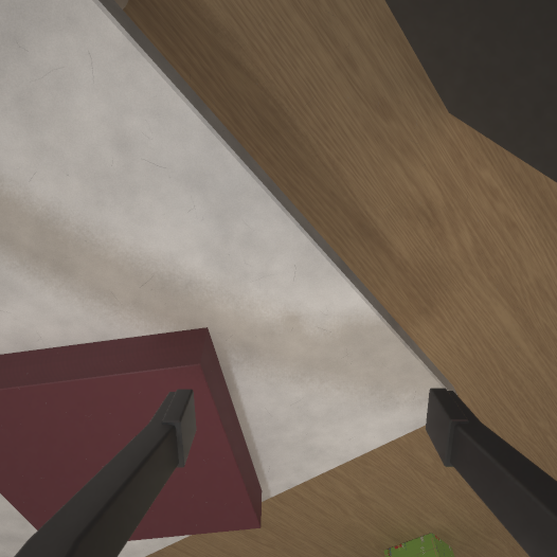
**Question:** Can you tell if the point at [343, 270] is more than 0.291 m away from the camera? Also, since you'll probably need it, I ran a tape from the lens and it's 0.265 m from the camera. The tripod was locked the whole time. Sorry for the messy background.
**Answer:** no

